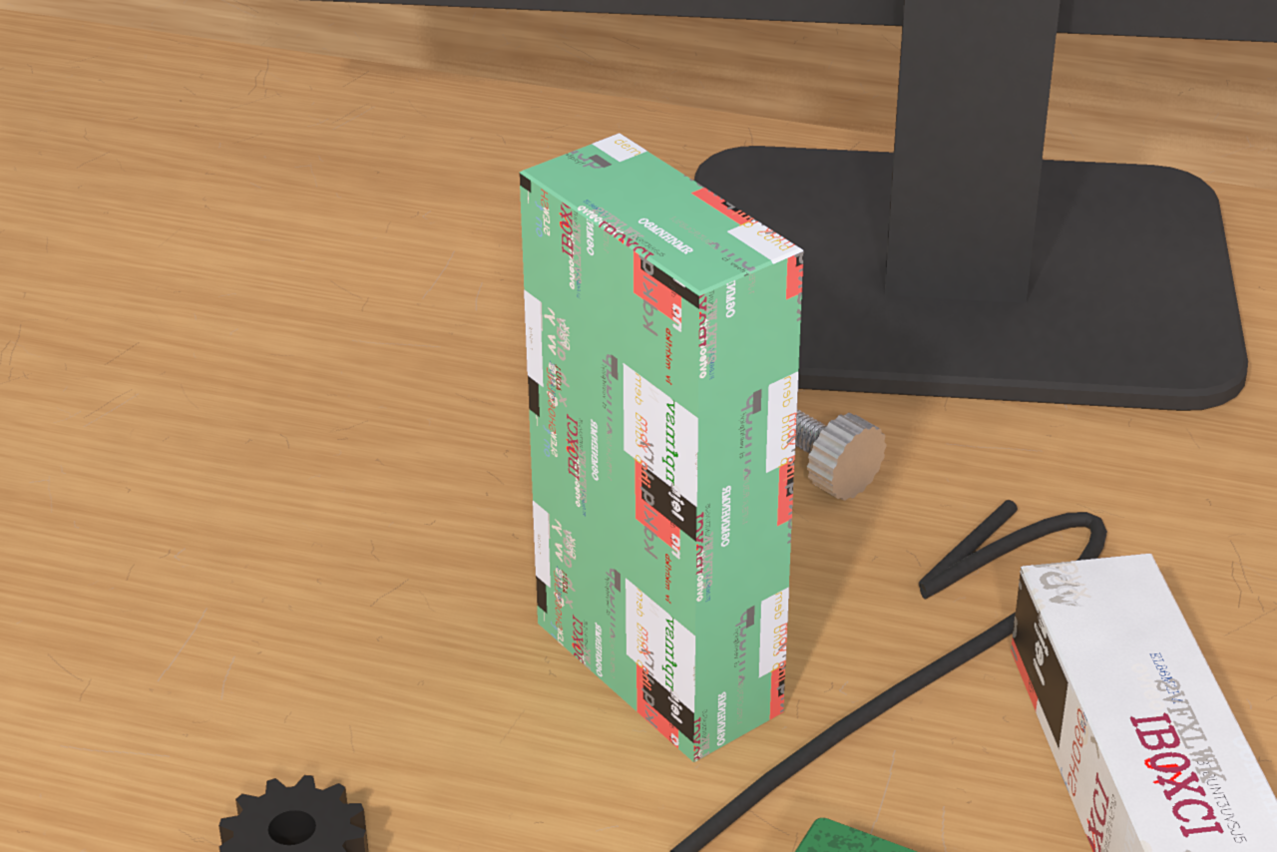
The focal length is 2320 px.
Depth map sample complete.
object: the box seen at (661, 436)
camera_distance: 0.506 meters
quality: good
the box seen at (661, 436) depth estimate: 0.506 meters
